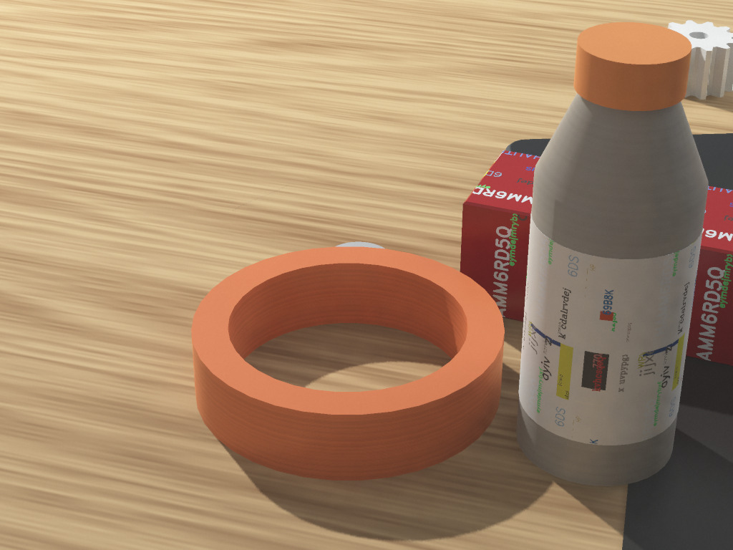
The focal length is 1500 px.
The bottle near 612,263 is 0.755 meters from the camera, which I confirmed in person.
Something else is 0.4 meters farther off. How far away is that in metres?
1.155 meters
